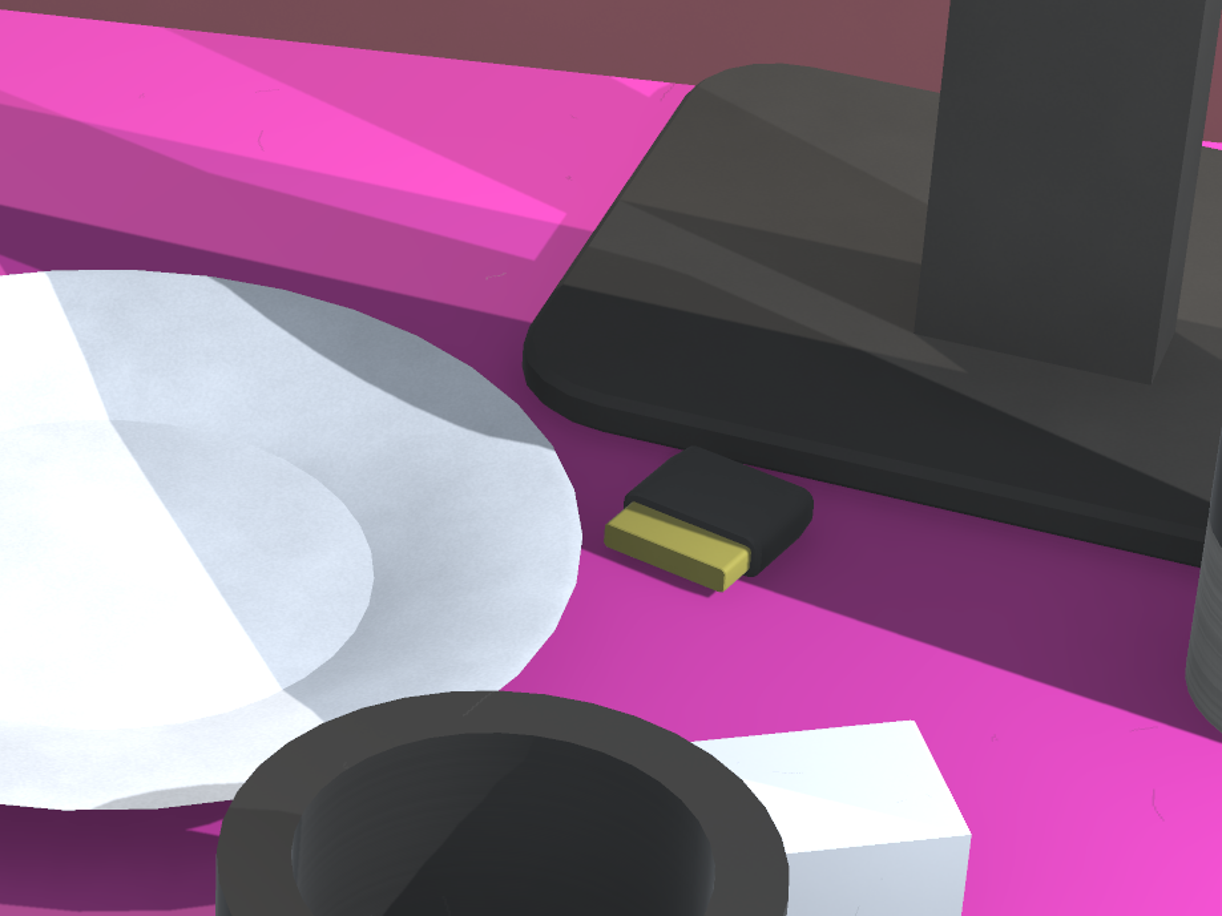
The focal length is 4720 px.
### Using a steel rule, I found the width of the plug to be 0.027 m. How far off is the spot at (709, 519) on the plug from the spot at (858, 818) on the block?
0.093 m.

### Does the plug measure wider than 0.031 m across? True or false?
False.

